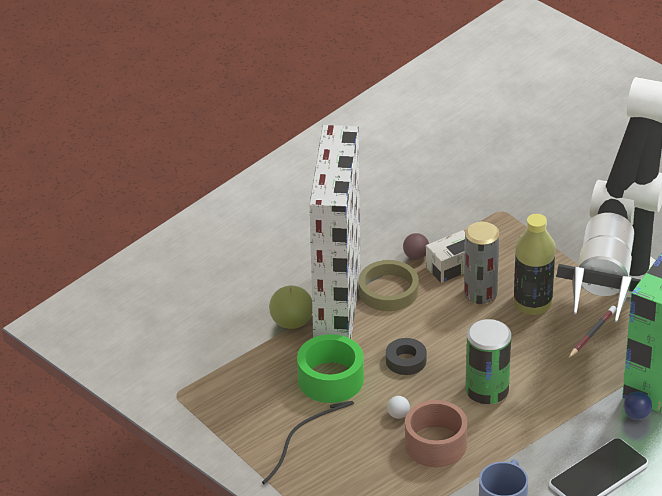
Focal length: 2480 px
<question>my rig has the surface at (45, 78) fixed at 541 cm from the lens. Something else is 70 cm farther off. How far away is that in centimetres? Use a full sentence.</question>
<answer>That comes to 611 cm.</answer>
